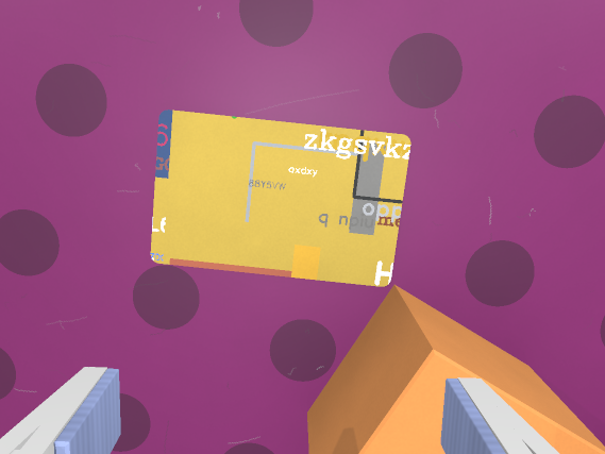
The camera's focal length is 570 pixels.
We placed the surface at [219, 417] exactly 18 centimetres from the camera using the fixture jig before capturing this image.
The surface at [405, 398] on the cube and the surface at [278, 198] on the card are 6.8 centimetres apart.
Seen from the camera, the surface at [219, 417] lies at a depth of 18 centimetres.
